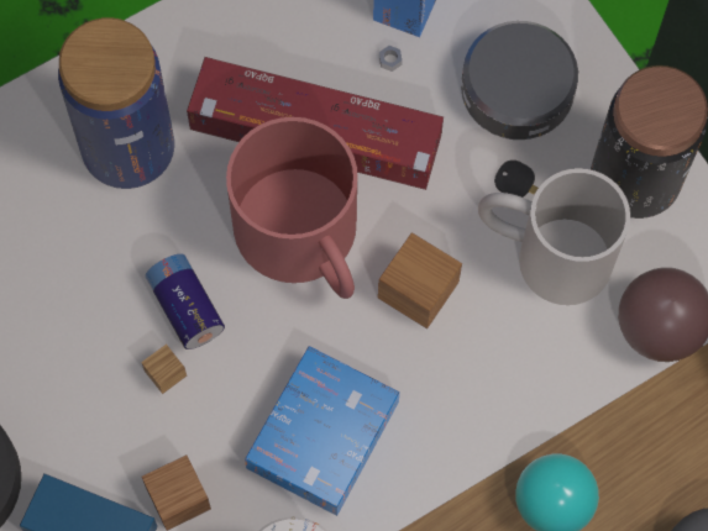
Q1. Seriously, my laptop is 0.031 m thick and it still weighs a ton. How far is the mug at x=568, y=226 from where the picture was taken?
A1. The range from the camera to the mug at x=568, y=226 is 1.47 m.

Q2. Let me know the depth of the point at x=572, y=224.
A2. The distance between the lens and the point at x=572, y=224 is 1.47 m.

